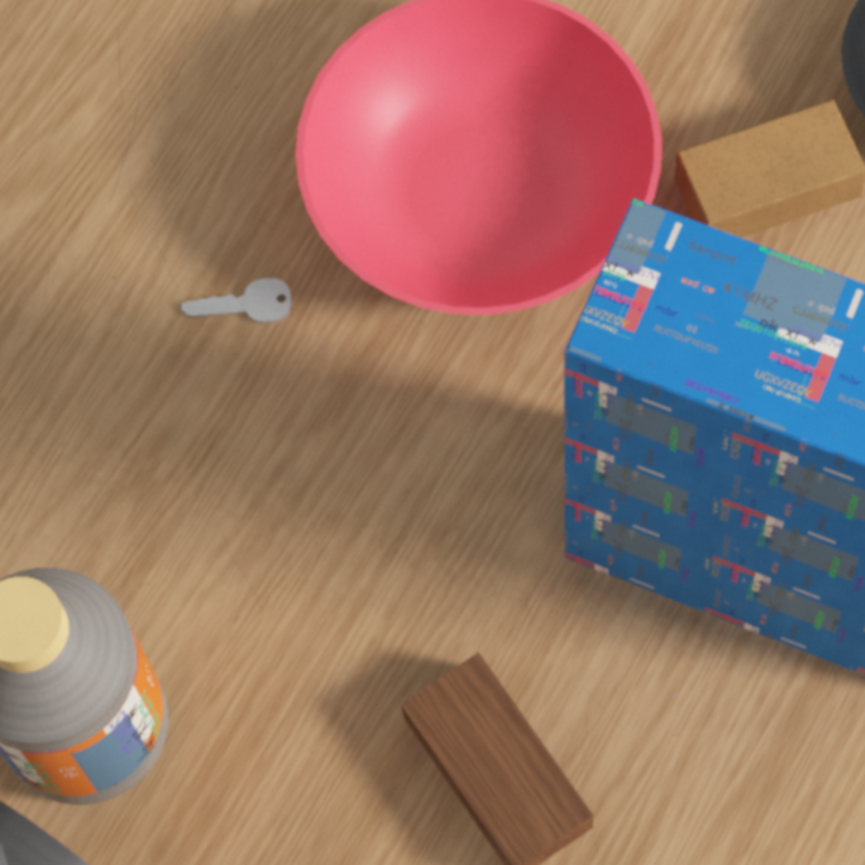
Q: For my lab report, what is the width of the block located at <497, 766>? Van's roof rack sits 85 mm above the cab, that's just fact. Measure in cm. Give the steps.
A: Distance from the camera: about 99.9 cm
Endpoints: (455, 794), (538, 737)
Size in the image = sqrt((538 - 455)^2 + (794 - 737)^2) = 101 px
Focal length: about 2660 px
Real size = distance from the camera * size in the image / focal length = 99.9 * 101 / 2660 = 3.8 cm
